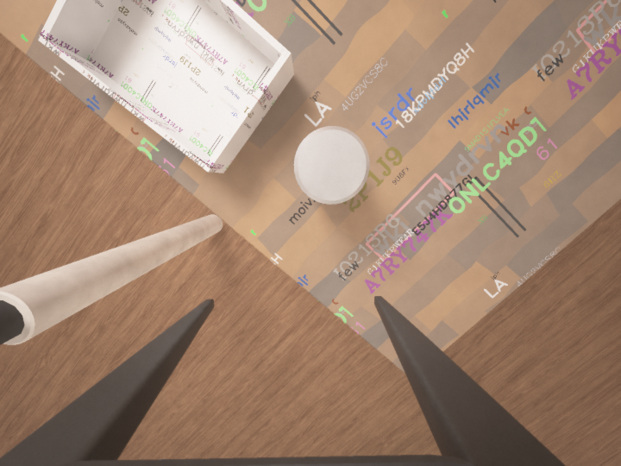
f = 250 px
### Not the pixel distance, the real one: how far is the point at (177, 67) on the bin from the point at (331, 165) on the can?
252 mm

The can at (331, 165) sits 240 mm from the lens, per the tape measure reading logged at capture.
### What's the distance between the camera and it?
240 mm

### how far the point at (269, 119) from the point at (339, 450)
1862 mm

